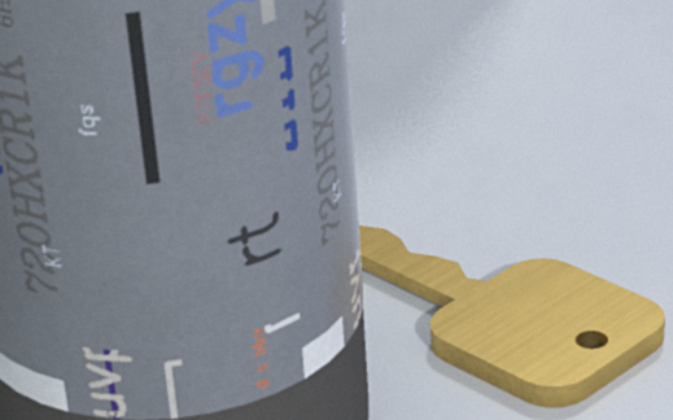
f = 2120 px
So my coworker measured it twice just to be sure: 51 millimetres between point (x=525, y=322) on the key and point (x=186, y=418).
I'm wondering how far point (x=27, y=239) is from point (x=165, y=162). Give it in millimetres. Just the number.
17
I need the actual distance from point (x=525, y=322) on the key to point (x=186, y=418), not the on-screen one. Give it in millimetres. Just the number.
51
